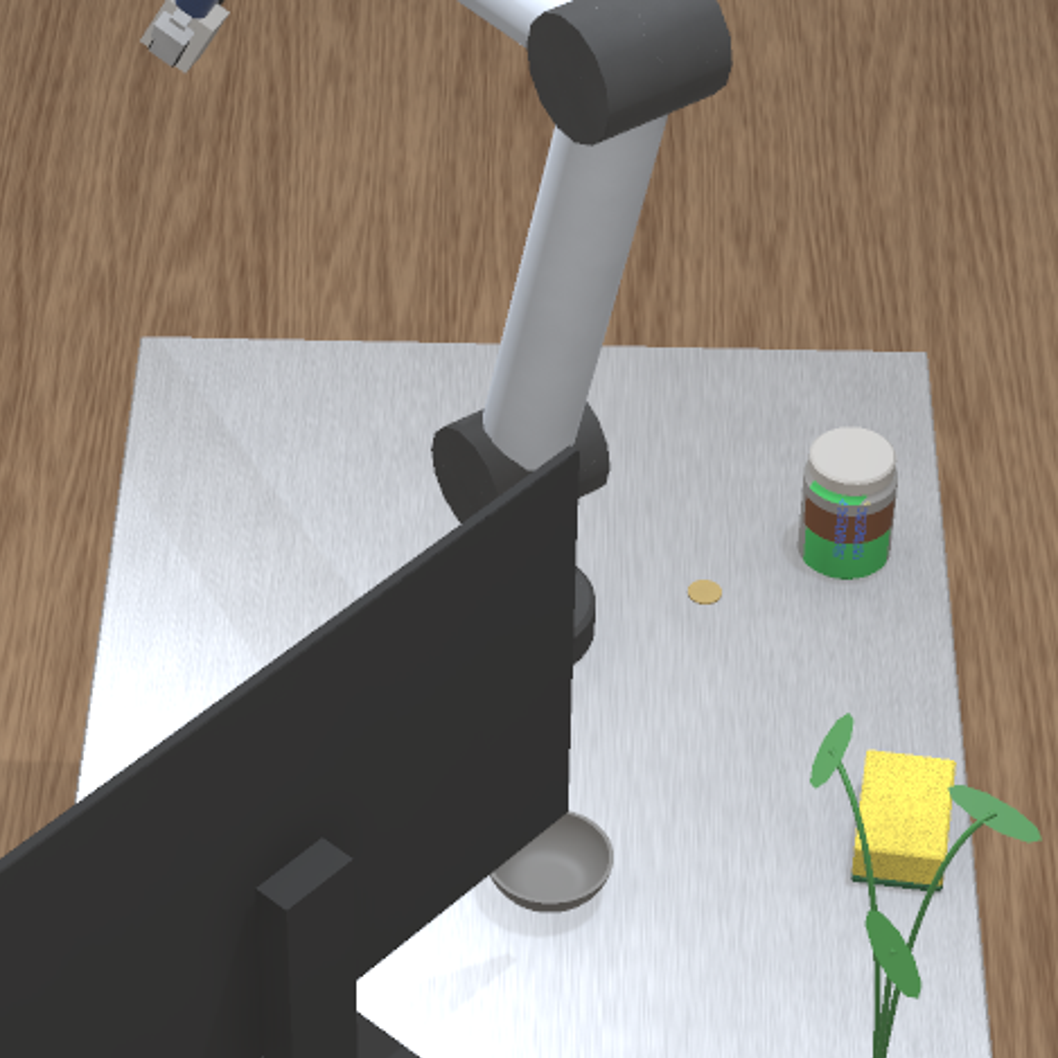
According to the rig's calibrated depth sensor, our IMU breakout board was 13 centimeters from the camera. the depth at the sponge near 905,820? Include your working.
True size ≈ 5.7 cm
Edge pixels: (862, 816), (947, 826)
Size in the image = √((947 − 862)² + (826 − 816)²) = 86 px
Focal length ≈ 3840 px
Depth = focal length × true size ÷ size in the image = 3840 × 5.7 ÷ 86 = 254.5 cm
